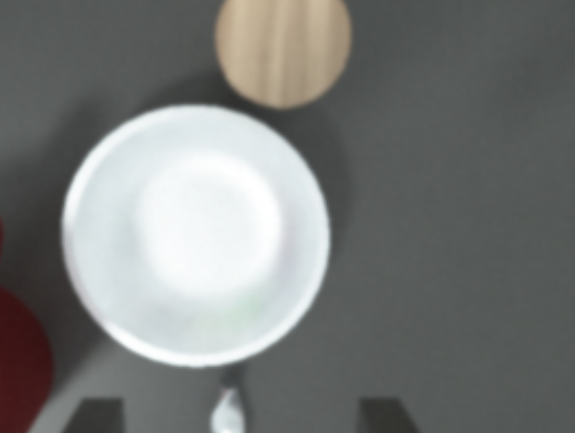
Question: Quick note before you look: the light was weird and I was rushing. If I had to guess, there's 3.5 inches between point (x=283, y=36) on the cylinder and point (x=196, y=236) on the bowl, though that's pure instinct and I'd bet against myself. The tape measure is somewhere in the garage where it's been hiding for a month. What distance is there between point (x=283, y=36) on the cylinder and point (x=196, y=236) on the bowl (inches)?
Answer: 3.8 inches.

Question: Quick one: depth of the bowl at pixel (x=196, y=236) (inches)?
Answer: 8.2 inches.

